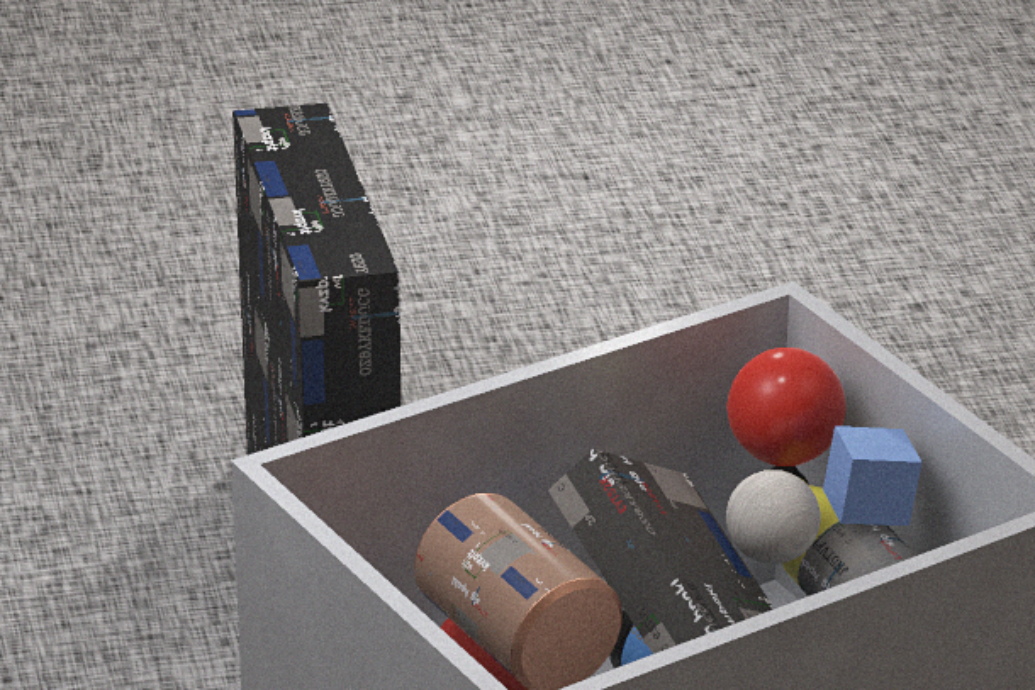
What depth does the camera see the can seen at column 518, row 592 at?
I'd estimate 2.21 metres.
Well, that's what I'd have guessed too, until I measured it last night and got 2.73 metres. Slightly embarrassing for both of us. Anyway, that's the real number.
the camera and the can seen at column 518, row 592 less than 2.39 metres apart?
No.
